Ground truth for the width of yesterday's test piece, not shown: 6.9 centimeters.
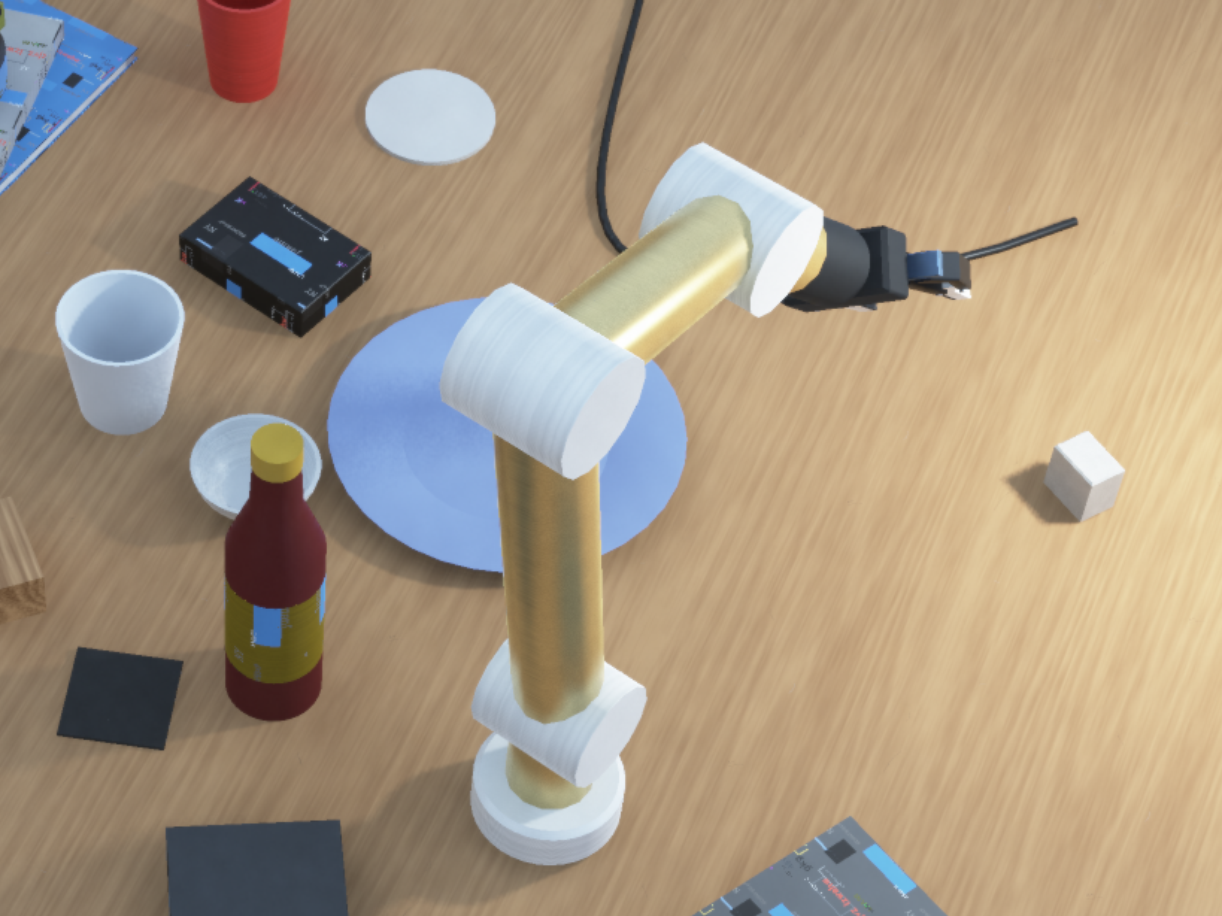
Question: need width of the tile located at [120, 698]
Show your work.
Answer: Depth ≈ 207.7 cm
Edge pixels: (67, 691), (173, 705)
Size in pixels = sqrt((173 - 67)^2 + (705 - 691)^2) = 107 px
Focal length ≈ 3370 px
Physical size = depth * size in pixels / focal length = 207.7 * 107 / 3370 = 6.6 cm
